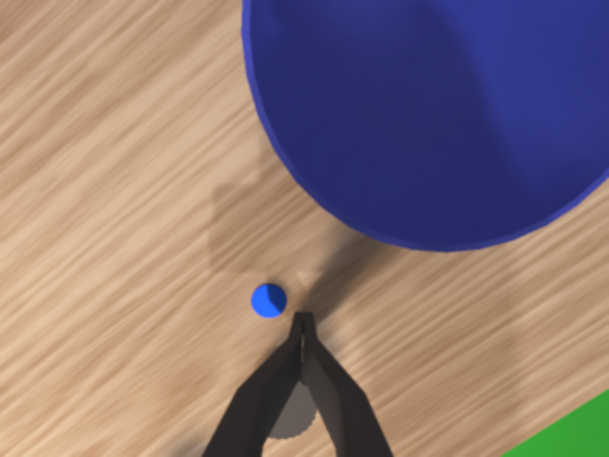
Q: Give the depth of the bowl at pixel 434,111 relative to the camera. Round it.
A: 5 inches
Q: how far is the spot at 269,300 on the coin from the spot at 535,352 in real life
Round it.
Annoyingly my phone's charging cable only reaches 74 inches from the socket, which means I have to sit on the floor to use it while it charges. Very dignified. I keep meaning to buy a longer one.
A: 7 inches
